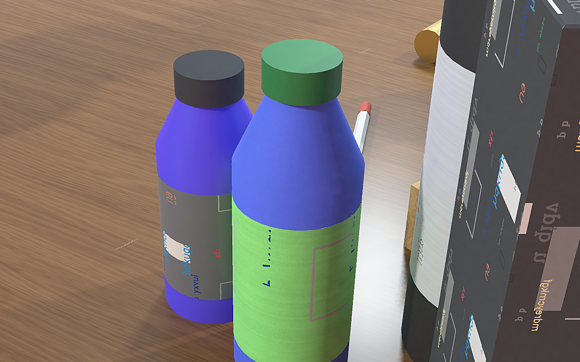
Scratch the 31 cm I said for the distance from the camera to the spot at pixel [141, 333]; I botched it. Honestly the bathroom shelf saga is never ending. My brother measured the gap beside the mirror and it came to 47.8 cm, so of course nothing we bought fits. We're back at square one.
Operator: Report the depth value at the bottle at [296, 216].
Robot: 32.1 cm
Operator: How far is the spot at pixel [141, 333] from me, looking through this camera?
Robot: 40.3 cm
